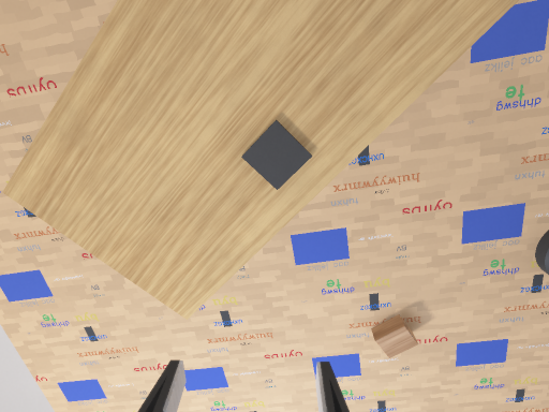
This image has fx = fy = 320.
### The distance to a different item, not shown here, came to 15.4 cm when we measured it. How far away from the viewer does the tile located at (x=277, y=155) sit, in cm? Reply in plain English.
Estimated at 38.2 cm.

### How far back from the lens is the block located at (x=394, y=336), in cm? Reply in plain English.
Depth: 45.7 cm.

